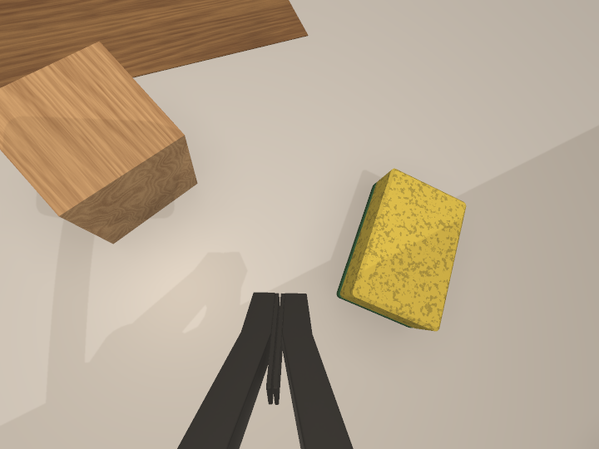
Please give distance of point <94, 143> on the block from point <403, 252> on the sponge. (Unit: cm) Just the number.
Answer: 16.7
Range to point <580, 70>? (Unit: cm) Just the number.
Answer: 31.1
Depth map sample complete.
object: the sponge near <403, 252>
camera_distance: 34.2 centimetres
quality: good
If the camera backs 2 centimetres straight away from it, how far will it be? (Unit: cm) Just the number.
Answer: 36.2
